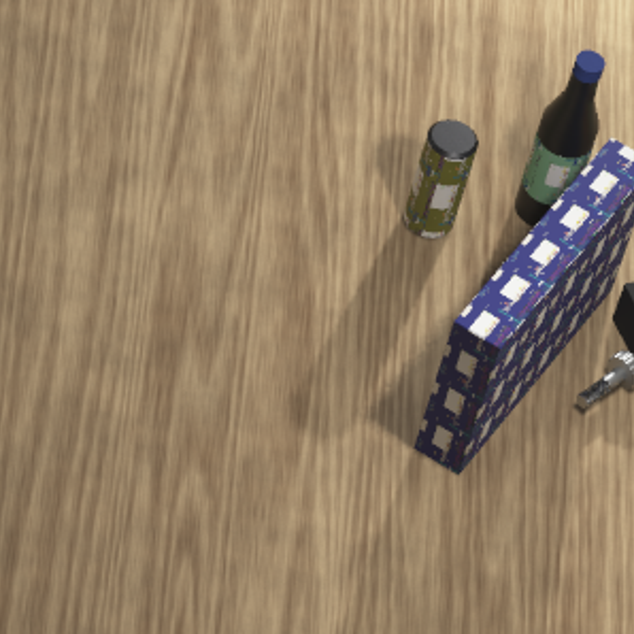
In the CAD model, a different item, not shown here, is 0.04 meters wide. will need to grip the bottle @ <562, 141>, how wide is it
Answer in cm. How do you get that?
Depth: about 551.9 cm
Edges: (537, 130), (591, 148)
Size in the image = sqrt((591 - 537)^2 + (148 - 130)^2) = 57 px
Focal length: about 5390 px
Real size = depth * size in the image / focal length = 551.9 * 57 / 5390 = 5.8 cm
